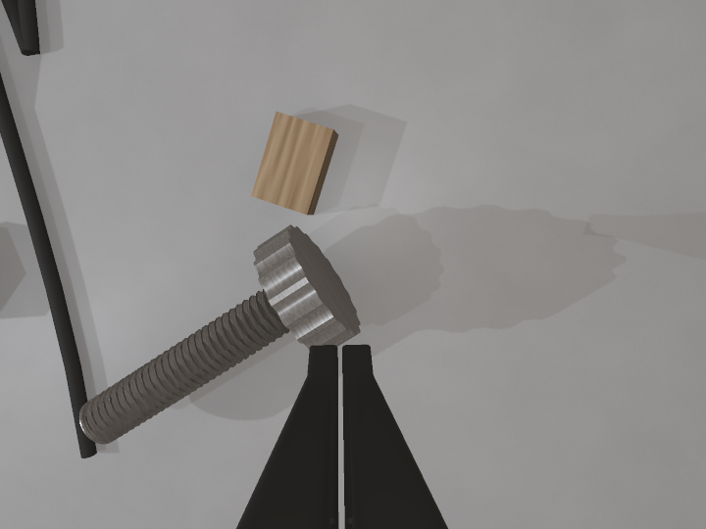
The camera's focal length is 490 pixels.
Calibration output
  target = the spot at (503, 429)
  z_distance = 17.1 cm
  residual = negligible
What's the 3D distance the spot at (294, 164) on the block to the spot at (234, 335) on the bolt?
5.9 cm
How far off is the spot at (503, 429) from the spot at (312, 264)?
9 cm
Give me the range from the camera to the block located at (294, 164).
16.1 cm
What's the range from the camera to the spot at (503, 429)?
17.1 cm
